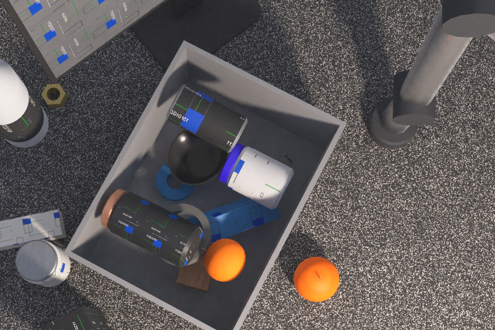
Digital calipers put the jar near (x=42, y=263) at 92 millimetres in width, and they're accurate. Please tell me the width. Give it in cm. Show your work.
Physical size ≈ 9.2 cm (your figure)
There's nothing to calculate: the width is 9.2 cm.
